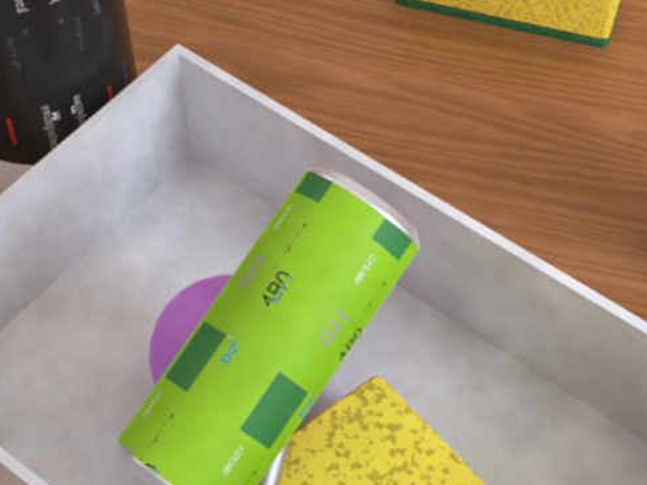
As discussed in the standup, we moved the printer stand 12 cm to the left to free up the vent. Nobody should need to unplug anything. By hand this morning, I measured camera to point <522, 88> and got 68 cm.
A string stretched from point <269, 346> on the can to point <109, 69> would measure 16 cm.
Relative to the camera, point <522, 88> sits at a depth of 68 cm.
